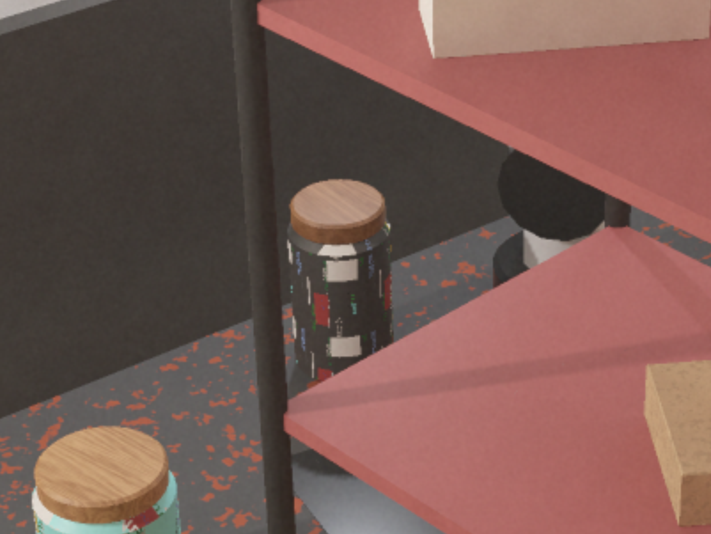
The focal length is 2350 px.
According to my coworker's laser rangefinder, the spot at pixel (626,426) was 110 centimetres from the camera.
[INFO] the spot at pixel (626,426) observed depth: 110 centimetres
